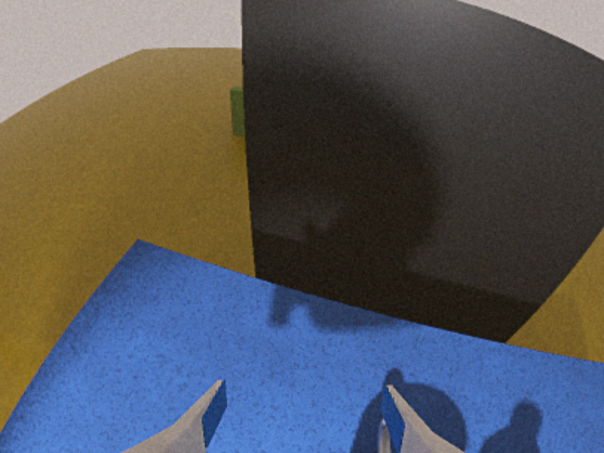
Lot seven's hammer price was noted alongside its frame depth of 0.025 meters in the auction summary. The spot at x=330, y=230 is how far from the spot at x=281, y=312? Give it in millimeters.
431
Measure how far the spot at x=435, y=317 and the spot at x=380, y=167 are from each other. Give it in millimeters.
468
